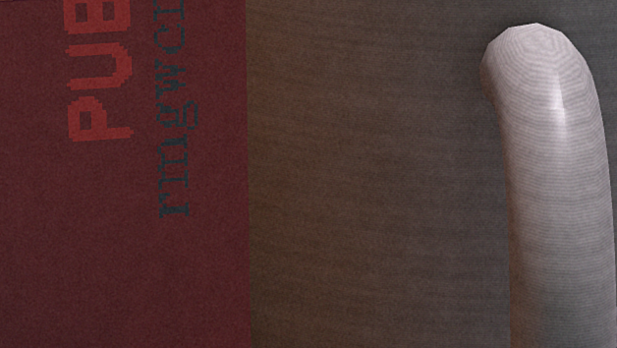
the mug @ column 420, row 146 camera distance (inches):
9.6
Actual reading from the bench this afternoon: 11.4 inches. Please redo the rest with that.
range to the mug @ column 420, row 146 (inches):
11.4
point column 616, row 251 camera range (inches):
11.6
